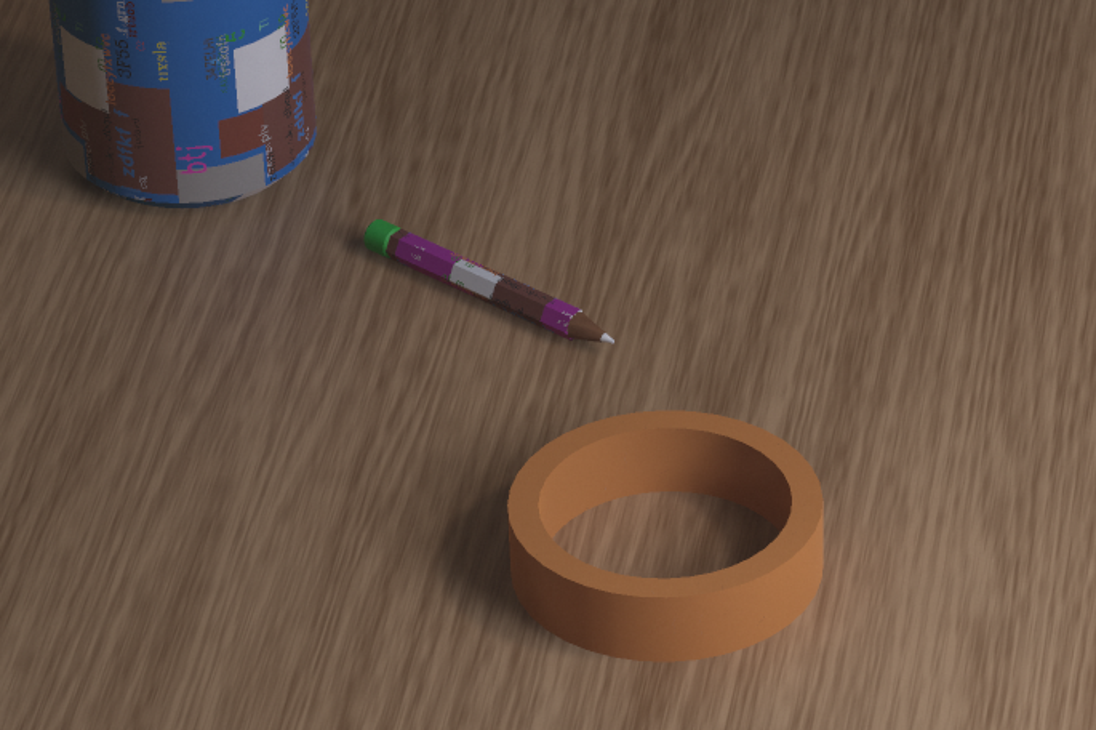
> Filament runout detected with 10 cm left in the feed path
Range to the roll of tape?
Around 169 cm
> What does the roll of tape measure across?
Around 9 cm
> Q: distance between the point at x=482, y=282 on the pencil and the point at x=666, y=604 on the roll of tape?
Around 20 cm
